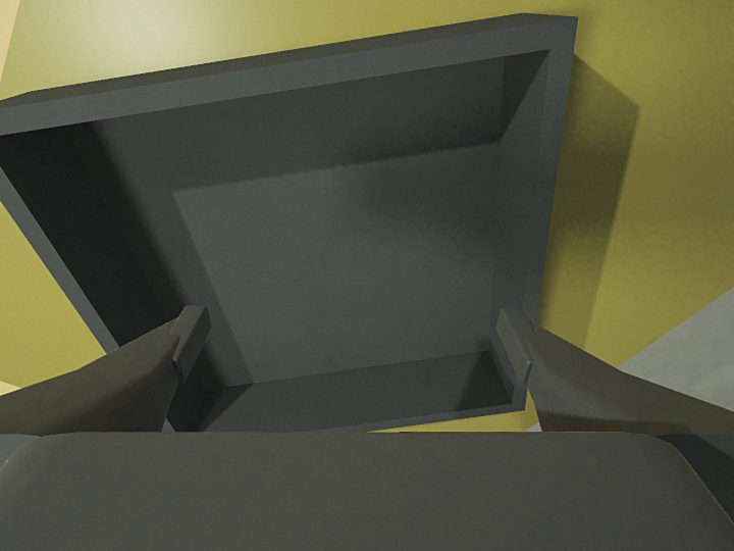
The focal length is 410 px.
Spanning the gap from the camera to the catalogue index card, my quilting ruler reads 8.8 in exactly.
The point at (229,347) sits 9.3 in from the camera.
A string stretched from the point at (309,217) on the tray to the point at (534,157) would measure 3.9 in.
